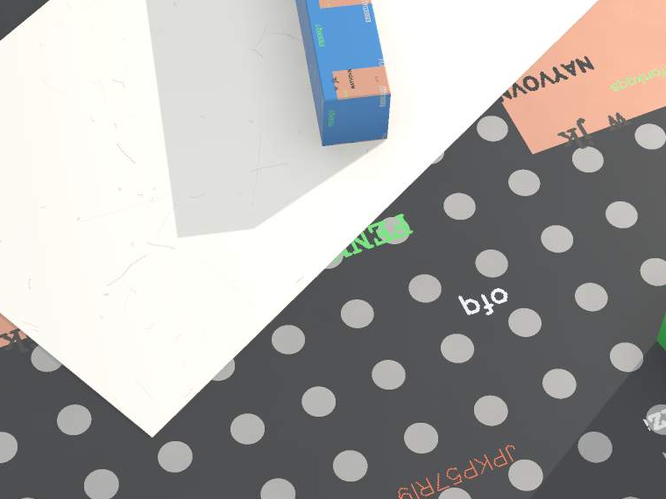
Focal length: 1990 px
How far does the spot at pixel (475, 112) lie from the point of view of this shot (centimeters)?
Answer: 116.8 centimetres.
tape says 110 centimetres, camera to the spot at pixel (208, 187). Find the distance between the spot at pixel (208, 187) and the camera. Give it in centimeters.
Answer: 110 centimetres.
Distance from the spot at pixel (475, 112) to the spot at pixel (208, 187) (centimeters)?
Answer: 15.9 centimetres.
